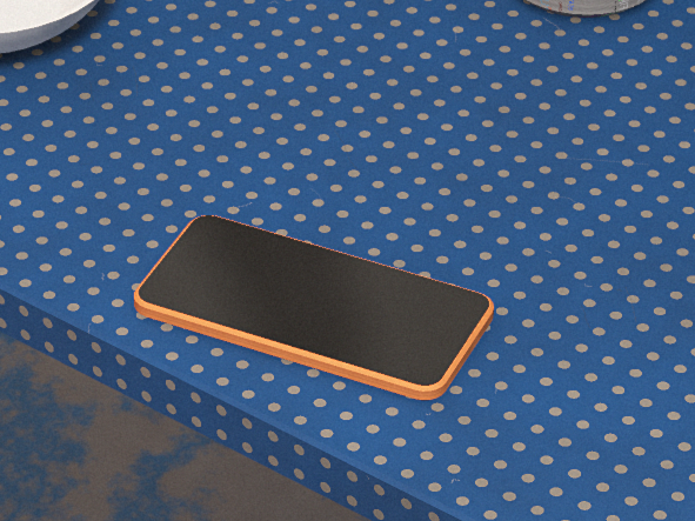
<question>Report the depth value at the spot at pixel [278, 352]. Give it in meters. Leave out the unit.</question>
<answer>1.44</answer>
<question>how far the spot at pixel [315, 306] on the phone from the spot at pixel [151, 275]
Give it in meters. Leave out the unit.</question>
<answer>0.08</answer>
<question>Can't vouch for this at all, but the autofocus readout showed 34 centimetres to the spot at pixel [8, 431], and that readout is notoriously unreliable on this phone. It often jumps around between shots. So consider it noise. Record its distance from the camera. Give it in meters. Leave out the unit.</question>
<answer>2.53</answer>
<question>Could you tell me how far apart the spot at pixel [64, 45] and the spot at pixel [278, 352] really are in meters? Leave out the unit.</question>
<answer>0.26</answer>
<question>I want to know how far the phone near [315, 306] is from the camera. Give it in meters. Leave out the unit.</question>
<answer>1.46</answer>
